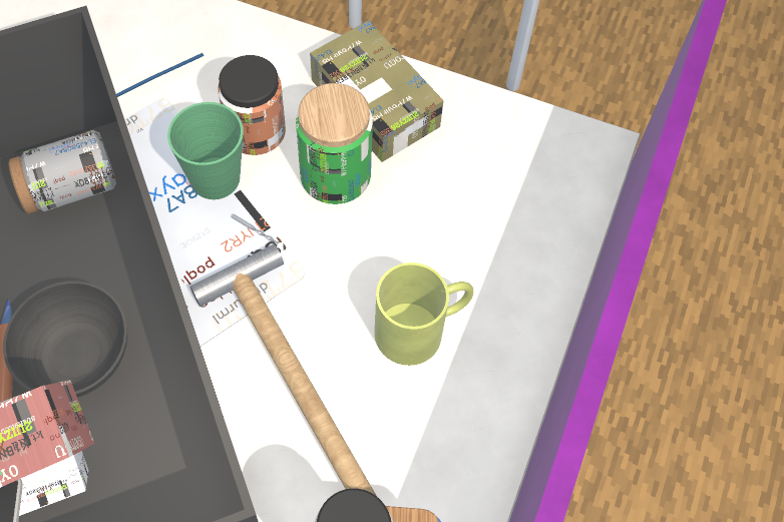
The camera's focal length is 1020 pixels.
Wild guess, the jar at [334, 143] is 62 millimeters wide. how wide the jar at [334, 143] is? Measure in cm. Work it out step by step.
Depth ≈ 117.2 cm
Opposite edges: (298, 143), (371, 143)
Size in the image = 371 - 298 = 73 px
Actual size = depth × size in the image / focal length = 117.2 × 73 / 1020 = 8.4 cm
